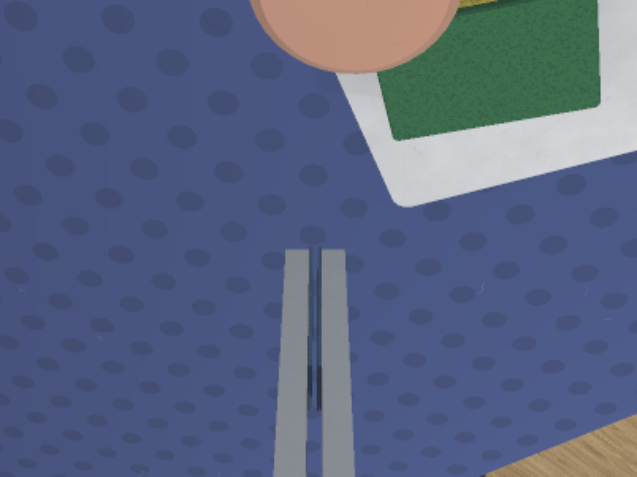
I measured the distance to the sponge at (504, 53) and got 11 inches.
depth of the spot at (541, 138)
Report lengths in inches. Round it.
The depth is 13 inches.
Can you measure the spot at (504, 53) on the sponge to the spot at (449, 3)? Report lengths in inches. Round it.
4 inches
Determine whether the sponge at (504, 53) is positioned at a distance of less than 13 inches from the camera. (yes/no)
yes
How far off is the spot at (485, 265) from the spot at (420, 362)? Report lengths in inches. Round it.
It comes to 3 inches.
